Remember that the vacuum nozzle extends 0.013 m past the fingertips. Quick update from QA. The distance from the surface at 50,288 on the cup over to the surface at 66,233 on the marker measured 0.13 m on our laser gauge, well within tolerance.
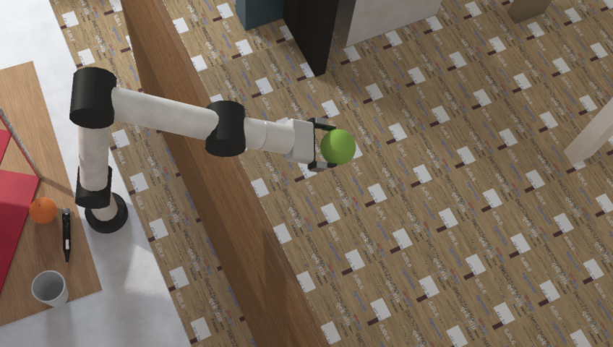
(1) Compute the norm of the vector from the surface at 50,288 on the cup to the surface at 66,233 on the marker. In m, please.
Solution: 0.13 m
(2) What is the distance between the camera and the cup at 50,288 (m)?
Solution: 1.62 m
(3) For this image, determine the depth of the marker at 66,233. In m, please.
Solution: 1.66 m
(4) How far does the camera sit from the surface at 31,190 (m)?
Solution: 1.71 m
